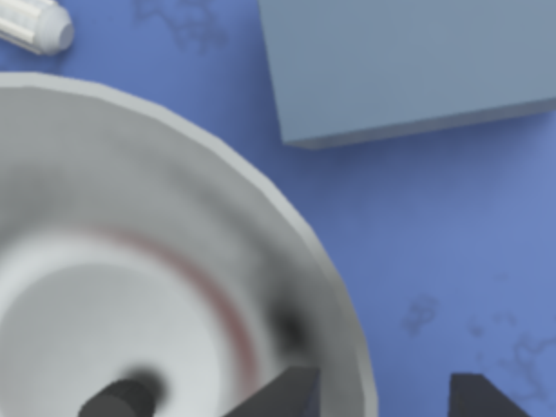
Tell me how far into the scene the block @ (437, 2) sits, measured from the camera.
13.9 centimeters or so.
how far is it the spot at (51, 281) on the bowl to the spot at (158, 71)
Estimated: 6.9 centimeters.
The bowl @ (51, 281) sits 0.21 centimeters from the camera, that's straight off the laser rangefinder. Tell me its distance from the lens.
That 0.21 centimeters doesn't fit this picture. I'd estimate 21.2 centimeters.
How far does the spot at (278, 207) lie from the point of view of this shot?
16 centimeters, roughly.
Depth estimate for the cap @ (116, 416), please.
19.6 centimeters from the camera.
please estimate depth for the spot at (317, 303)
The depth is 17.4 centimeters.
